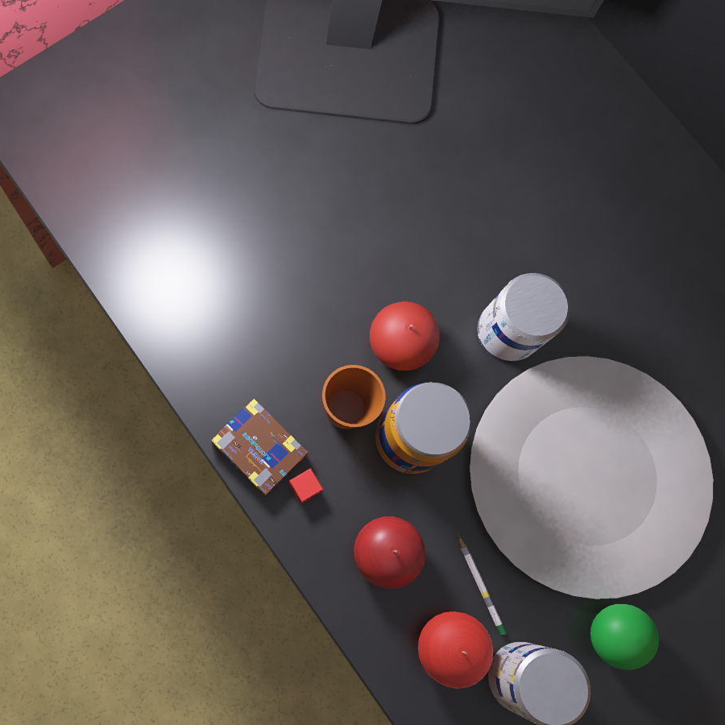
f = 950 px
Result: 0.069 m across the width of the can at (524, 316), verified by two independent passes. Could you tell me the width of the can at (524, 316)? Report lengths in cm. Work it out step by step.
Real size = 6.9 cm (your figure)
Answer: 6.9 cm
